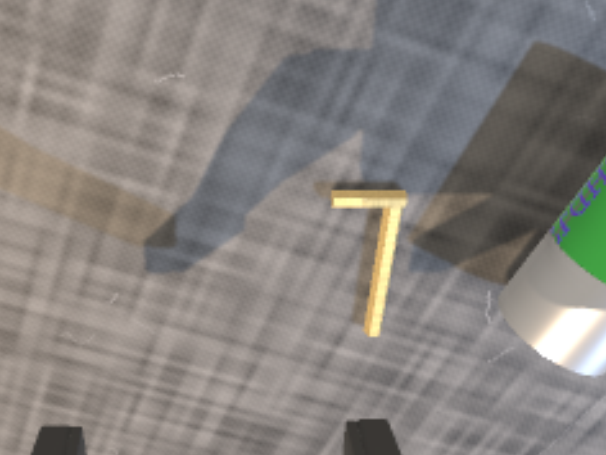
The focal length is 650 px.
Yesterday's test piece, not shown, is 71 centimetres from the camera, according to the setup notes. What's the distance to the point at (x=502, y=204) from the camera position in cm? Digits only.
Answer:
15.5
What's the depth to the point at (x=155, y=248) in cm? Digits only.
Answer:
15.1
